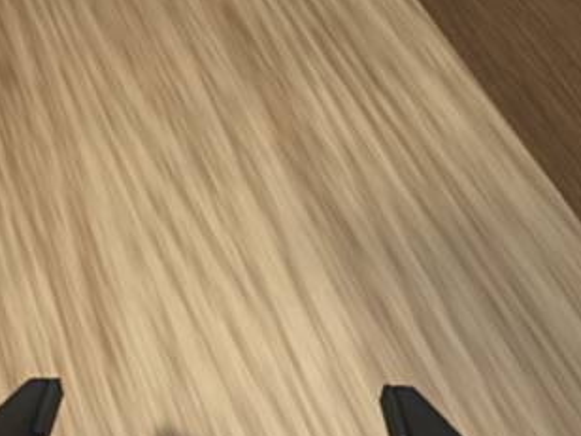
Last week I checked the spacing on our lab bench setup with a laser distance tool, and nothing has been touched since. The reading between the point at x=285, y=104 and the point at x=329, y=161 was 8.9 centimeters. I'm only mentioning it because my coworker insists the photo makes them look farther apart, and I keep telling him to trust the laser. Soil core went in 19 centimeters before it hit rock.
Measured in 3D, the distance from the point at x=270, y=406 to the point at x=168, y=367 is 10.8 centimeters.
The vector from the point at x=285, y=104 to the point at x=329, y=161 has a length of 8.9 centimeters.
